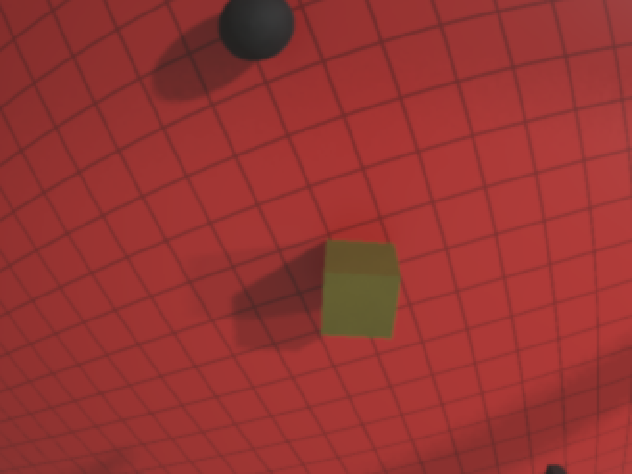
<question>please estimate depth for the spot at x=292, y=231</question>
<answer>22.1cm</answer>
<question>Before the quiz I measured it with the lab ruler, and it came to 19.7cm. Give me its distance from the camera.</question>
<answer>19.7cm</answer>
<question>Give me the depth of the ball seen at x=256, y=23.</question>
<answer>14.1cm</answer>
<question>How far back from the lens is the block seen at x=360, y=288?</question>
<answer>17.5cm</answer>
